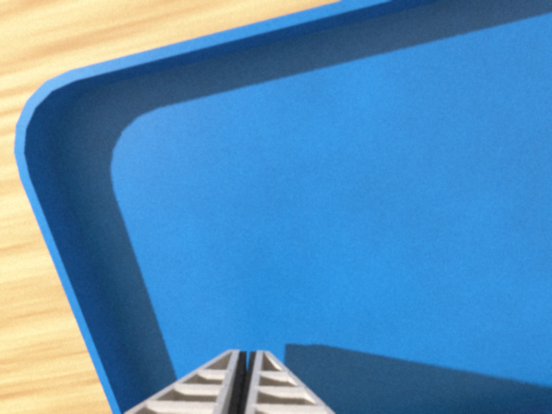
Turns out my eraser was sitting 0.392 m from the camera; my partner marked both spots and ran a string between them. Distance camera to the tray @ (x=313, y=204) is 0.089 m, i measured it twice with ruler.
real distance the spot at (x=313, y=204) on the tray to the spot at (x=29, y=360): 0.094 m.
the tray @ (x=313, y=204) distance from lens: 0.089 m.
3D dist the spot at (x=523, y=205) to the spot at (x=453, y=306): 0.031 m.
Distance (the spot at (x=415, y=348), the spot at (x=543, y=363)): 0.035 m.
